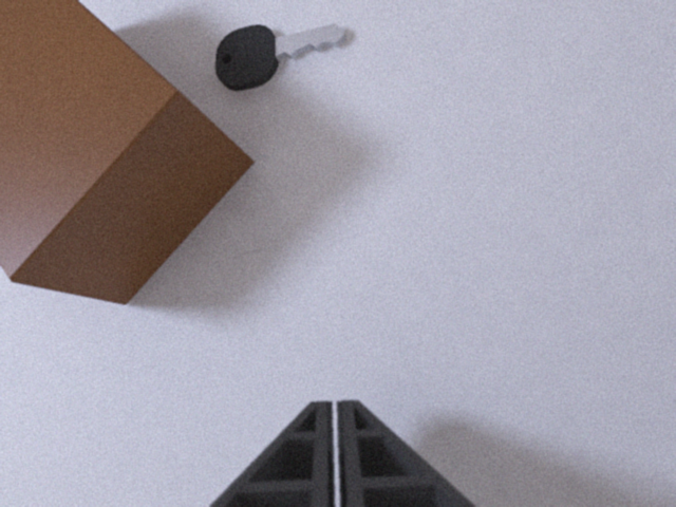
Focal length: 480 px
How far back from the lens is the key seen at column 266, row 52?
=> Estimated at 6.6 inches.
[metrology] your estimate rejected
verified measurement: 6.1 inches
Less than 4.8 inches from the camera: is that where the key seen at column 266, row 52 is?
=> nope
